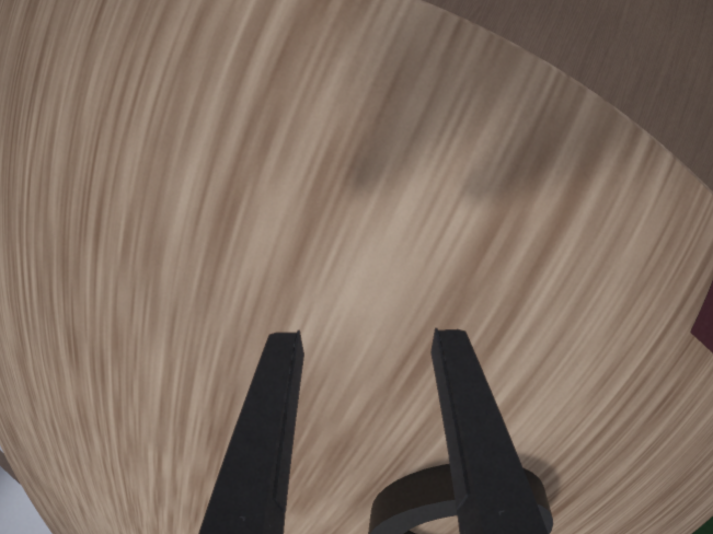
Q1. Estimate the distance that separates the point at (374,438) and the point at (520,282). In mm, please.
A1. 102

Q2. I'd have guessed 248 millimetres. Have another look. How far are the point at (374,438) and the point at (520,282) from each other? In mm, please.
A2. 102

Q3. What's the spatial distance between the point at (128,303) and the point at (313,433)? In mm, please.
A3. 114

